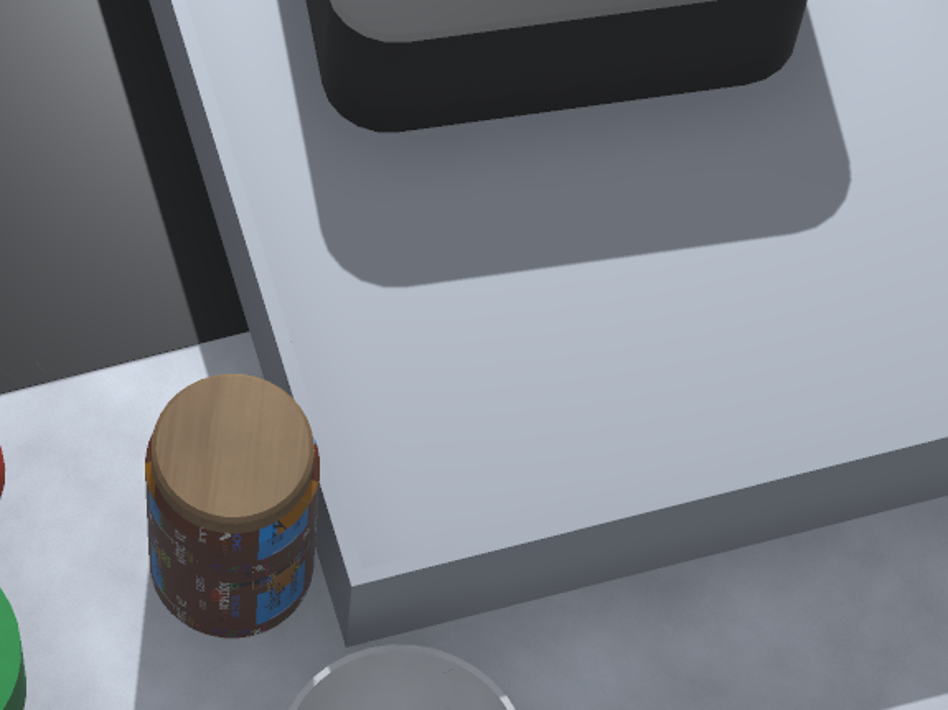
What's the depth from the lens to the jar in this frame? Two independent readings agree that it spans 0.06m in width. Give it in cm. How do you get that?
True size = 6.0 cm (as stated)
Edge pixels: (147, 505), (317, 505)
Size in the image = 317 - 147 = 170 px
Focal length ~ 3550 px
Depth = focal length * true size / size in the image = 3550 * 6.0 / 170 = 125.3 cm
